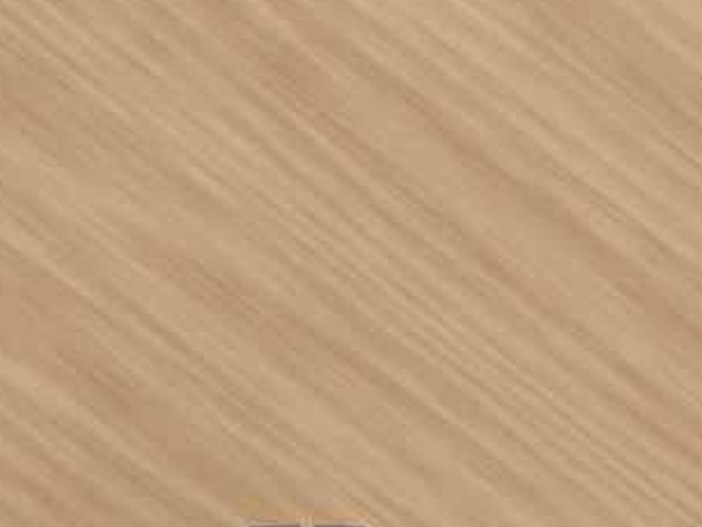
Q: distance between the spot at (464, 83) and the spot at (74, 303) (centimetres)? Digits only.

5.8

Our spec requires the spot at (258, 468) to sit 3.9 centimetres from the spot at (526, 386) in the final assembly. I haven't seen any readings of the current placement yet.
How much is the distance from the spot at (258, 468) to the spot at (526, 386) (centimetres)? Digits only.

3.7

